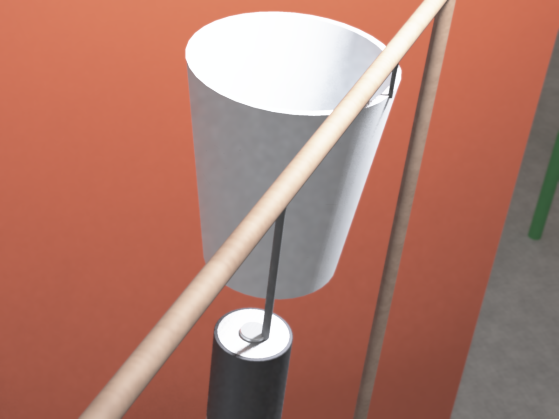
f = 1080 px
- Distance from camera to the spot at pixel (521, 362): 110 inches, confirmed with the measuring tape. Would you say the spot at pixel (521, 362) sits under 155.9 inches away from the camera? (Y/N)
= Y
